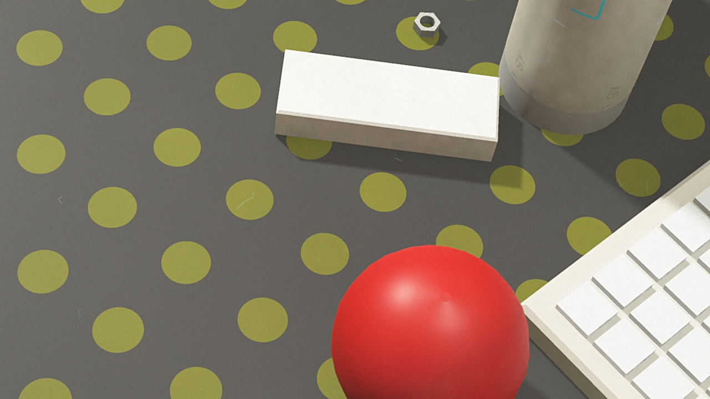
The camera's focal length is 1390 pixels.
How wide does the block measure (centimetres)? 3.4 cm
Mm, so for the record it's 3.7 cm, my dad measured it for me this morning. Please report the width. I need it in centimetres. 3.7 cm
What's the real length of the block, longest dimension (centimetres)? 9.4 cm
